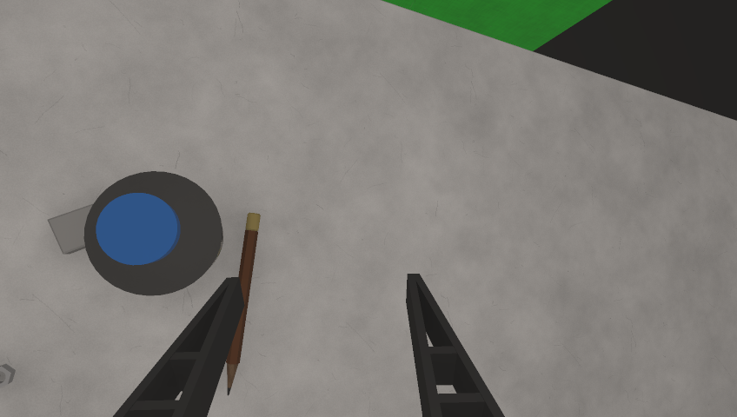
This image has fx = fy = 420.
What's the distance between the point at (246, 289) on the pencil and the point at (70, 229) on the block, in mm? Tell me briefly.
Roughly 126 mm in a straight line.
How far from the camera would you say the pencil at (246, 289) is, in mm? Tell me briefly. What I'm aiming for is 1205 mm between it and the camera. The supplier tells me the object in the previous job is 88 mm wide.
329 mm, roughly.
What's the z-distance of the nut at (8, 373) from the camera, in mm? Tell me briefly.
Depth: 279 mm.
